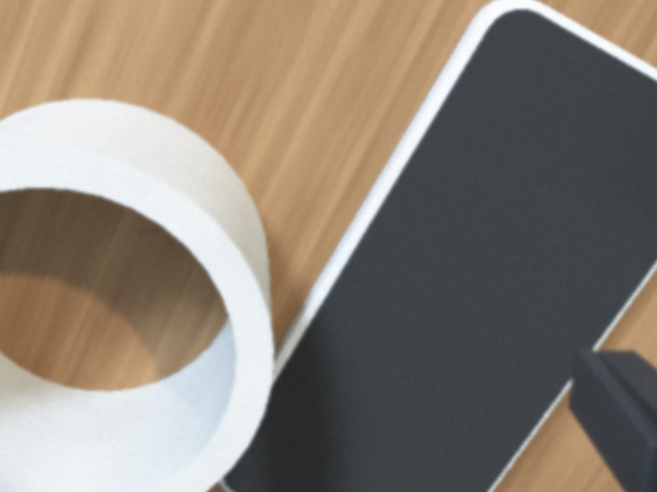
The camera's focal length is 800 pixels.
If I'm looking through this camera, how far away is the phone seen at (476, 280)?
It's 211 millimetres away.
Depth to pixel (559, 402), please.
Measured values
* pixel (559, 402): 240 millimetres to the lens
The answer is 240 millimetres.
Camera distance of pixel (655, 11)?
200 millimetres from the camera.
